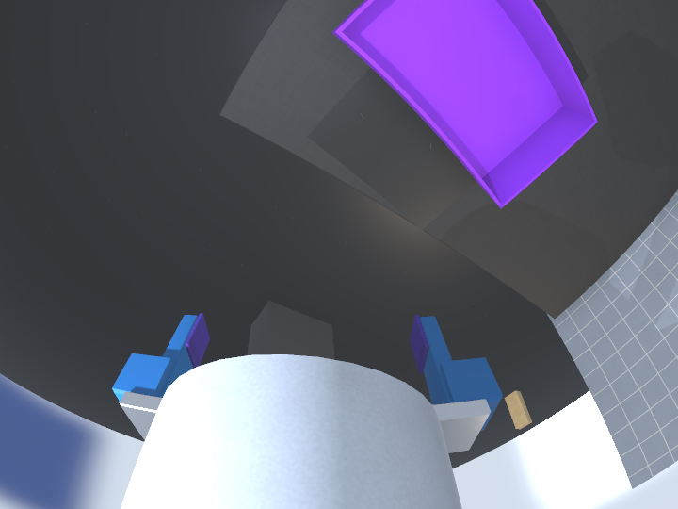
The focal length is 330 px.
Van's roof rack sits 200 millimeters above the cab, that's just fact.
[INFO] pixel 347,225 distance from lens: 1474 millimeters
